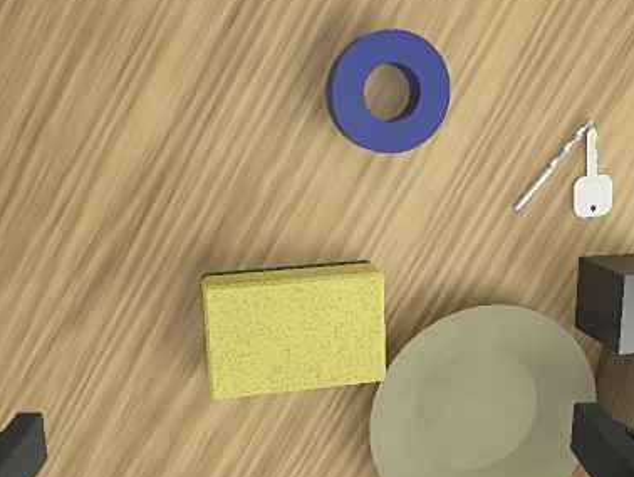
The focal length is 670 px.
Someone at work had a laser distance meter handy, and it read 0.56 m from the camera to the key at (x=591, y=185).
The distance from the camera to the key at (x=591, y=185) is 0.56 m.
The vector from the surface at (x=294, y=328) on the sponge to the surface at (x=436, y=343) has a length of 0.126 m.
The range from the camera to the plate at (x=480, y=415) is 0.585 m.
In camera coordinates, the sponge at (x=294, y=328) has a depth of 0.501 m.
